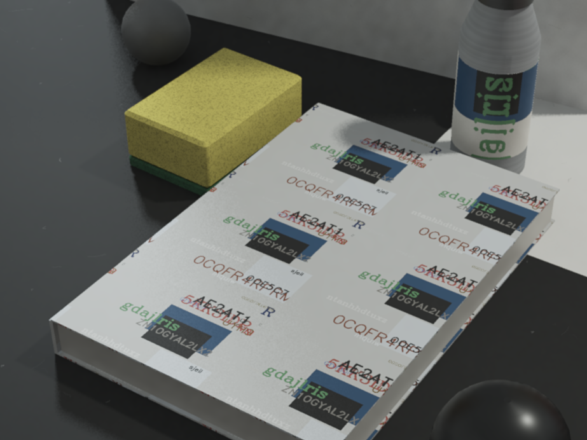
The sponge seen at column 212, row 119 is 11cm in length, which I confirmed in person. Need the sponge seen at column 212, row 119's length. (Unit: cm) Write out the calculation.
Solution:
Physical span = 11.0 cm (your figure)
No estimate is needed, so the answer is 11.0 cm.
